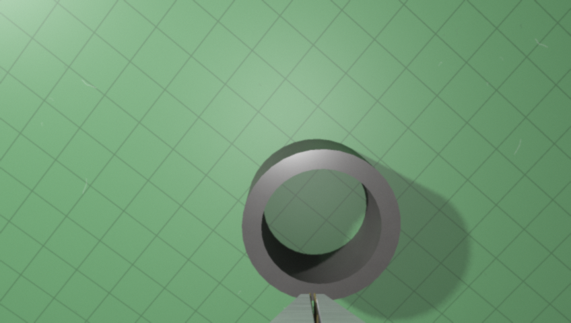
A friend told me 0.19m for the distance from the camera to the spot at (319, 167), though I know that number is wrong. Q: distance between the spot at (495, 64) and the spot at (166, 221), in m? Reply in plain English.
Between the spot at (495, 64) and the spot at (166, 221), the distance is 0.261m.
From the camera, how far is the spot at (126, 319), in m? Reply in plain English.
The scene depth at the spot at (126, 319) is 0.332m.
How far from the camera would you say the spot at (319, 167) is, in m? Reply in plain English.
Measured from the camera, the spot at (319, 167) is 0.264m away.
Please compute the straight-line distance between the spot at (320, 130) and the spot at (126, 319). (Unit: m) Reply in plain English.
As the crow flies, the spot at (320, 130) to the spot at (126, 319) is 0.209m.
